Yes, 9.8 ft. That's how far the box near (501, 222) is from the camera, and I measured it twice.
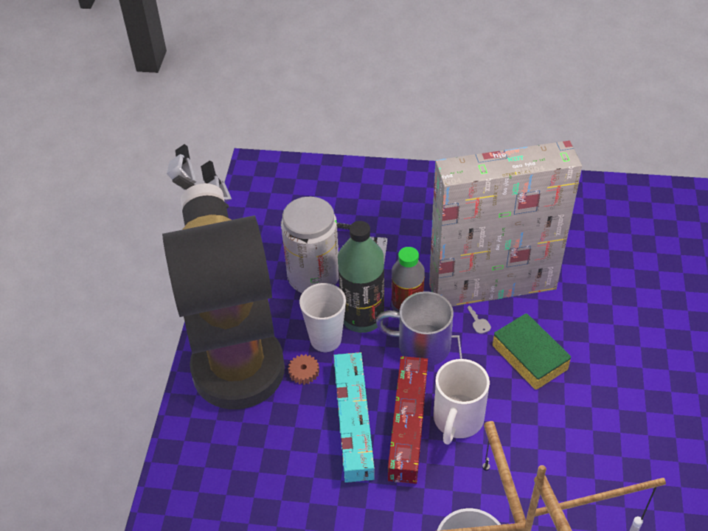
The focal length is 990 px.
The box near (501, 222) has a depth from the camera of 9.8 ft.
